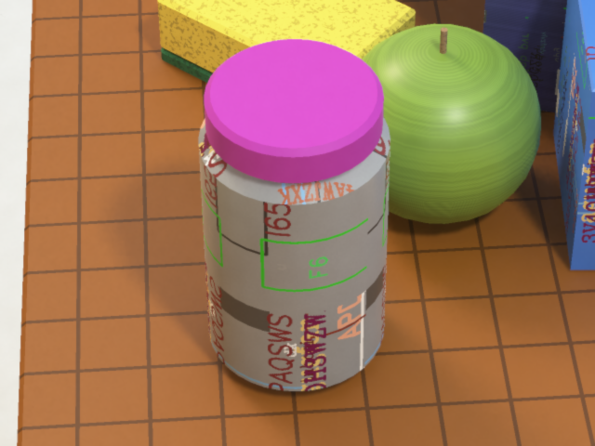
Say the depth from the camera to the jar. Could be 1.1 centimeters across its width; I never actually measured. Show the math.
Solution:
Real size: about 6.1 cm
Edges: (203, 215), (387, 215)
Size in the image = 387 - 203 = 184 px
Focal length: about 2080 px
Depth = focal length * real size / size in the image = 2080 * 6.1 / 184 = 69.0 cm
